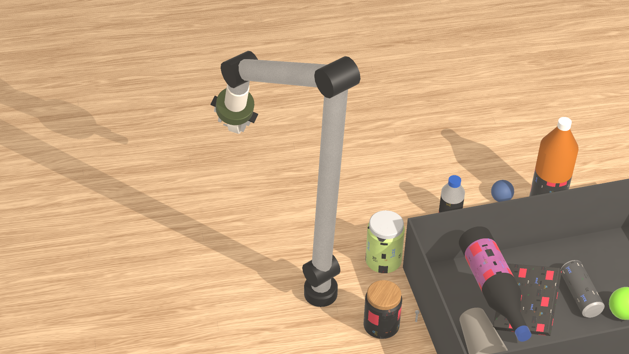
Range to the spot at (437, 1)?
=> 339 centimeters
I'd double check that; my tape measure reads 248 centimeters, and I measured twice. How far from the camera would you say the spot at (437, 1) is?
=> 248 centimeters
